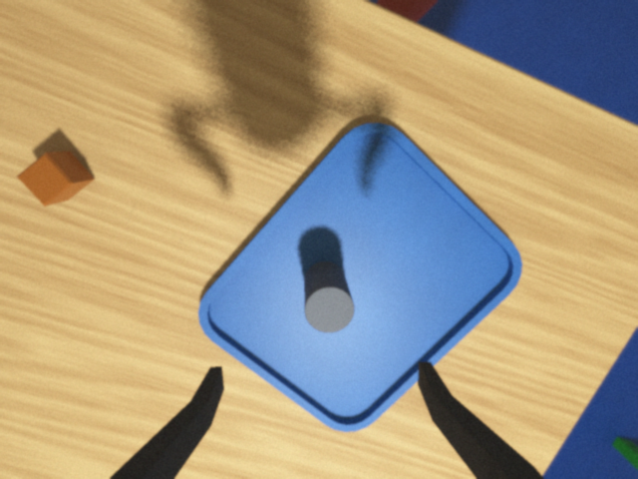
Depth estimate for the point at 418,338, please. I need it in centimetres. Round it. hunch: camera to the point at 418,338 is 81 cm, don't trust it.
33 cm
